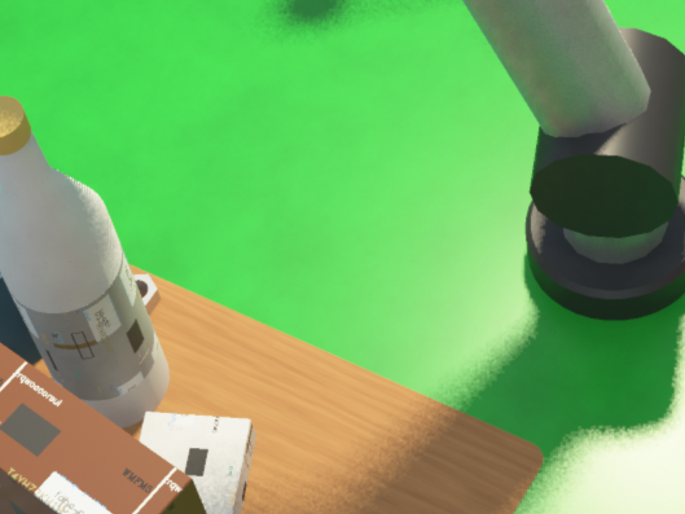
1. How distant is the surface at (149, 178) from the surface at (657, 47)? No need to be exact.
About 0.4 m, straight-line.
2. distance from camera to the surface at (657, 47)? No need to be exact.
1.3 m, roughly.
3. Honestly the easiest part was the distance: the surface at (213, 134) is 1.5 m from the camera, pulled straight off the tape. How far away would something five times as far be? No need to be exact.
That comes to 7.5 m.
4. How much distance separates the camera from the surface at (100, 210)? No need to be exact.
It's 1.2 m away.
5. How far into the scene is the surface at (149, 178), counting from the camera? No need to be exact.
It's 1.5 m away.
